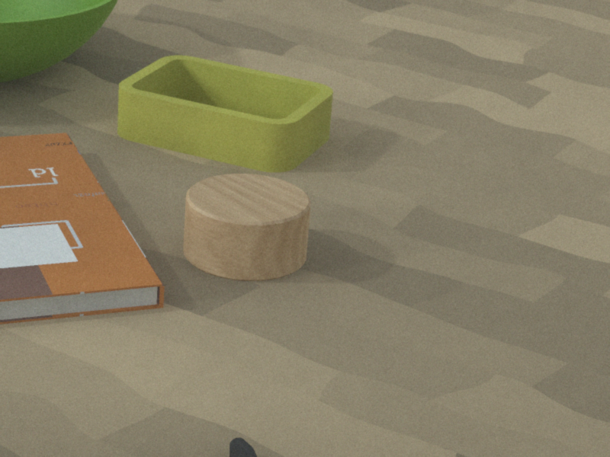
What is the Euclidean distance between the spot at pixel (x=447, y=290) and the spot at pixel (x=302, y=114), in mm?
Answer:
about 159 millimeters
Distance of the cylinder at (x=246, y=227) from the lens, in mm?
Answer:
about 735 millimeters
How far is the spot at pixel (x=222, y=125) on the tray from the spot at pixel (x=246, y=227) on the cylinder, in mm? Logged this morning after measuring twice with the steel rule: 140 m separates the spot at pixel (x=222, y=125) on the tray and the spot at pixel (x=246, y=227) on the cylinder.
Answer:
140 m can't be right. It looks like about 141 millimeters.
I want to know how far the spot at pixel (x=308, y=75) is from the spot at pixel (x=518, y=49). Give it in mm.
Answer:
about 160 millimeters
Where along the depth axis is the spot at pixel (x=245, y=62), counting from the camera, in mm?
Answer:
about 1023 millimeters
